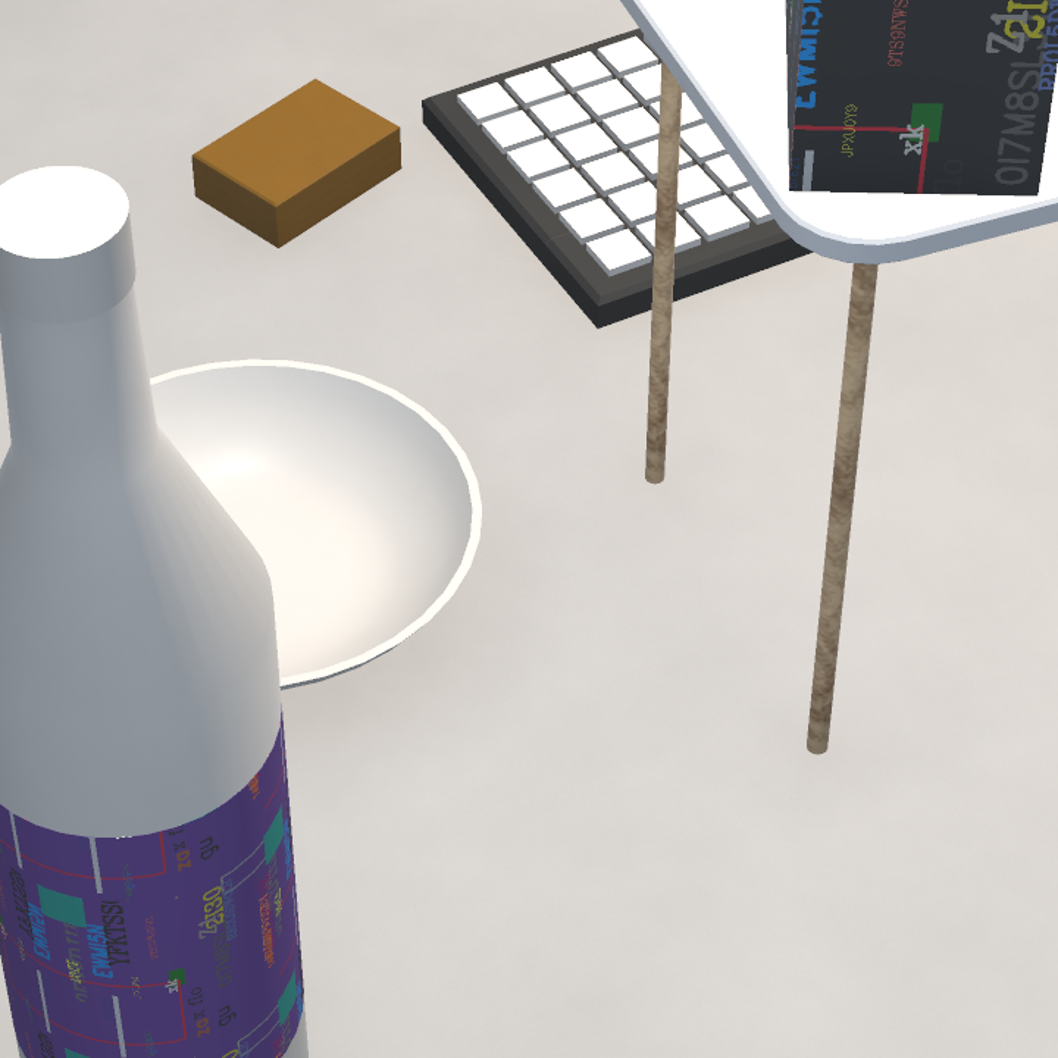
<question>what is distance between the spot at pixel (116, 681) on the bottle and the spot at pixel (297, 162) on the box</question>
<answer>approx. 446mm</answer>
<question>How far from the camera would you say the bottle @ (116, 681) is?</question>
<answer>approx. 683mm</answer>
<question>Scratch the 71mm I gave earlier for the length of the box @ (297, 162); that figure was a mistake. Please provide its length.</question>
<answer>approx. 65mm</answer>
